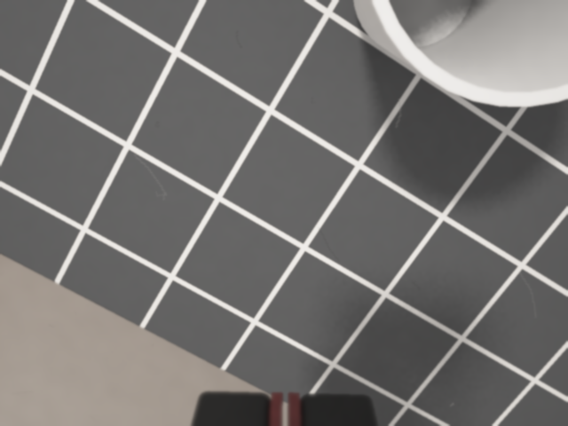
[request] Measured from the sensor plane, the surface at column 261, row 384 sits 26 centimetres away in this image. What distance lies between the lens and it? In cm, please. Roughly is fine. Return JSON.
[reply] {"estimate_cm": 26}
